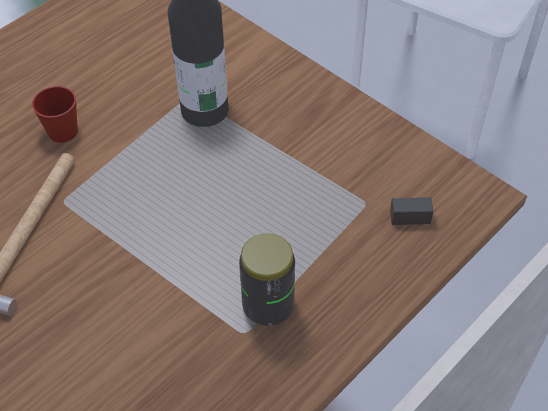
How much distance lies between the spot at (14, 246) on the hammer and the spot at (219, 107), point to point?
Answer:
43.1 centimetres
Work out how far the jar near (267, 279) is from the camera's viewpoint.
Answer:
119.7 centimetres
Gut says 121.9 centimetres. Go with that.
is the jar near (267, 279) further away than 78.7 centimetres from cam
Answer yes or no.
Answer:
yes
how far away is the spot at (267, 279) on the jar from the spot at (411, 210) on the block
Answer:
31.3 centimetres
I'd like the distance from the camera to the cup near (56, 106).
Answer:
153.5 centimetres
